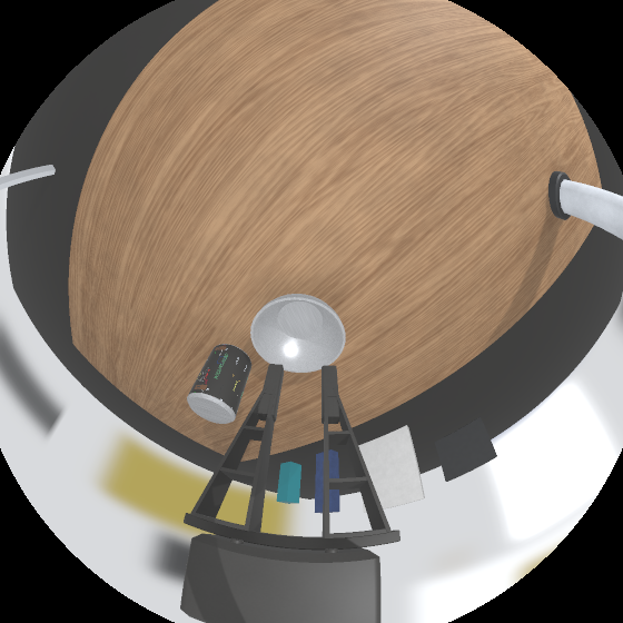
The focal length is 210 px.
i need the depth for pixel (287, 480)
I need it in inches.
roughly 79.7 in

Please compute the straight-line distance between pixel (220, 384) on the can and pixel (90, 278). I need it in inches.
roughly 14.8 in

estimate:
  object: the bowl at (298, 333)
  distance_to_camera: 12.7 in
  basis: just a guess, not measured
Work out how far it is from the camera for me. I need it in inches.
roughly 11.8 in

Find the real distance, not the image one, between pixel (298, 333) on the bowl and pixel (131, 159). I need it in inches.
roughly 14.5 in

